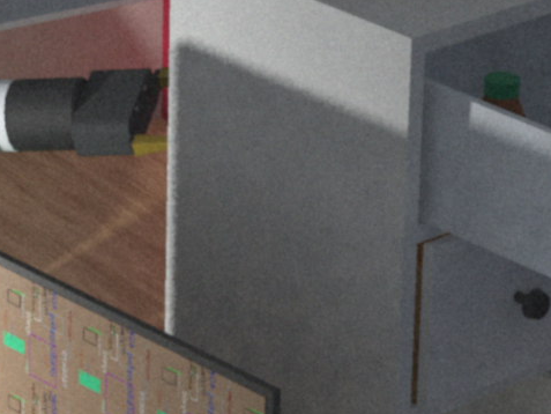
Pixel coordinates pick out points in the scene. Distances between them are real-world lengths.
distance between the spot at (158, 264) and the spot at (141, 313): 0.13 m
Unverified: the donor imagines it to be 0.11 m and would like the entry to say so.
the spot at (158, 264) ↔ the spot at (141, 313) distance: 0.13 m
